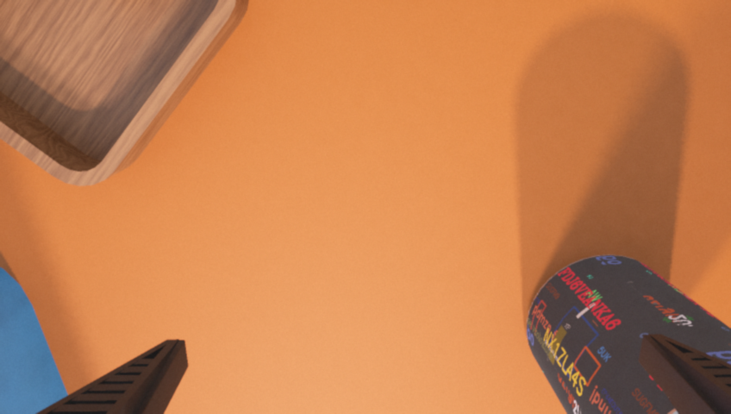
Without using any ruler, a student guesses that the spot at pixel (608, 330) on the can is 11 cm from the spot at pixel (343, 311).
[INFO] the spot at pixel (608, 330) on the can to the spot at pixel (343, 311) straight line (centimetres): 12.3
